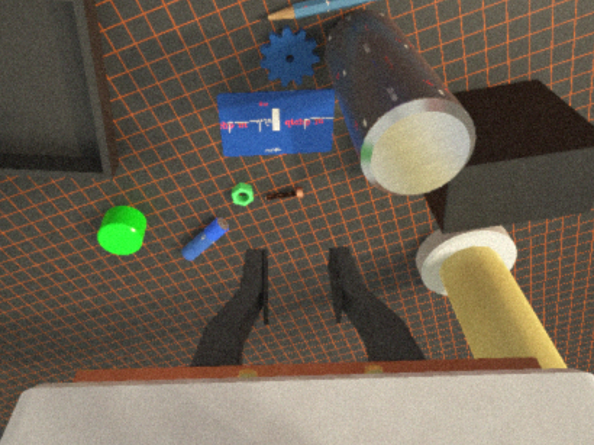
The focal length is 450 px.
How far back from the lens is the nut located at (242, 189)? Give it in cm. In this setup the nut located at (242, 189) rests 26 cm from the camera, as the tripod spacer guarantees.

The camera is 26 cm from the nut located at (242, 189).

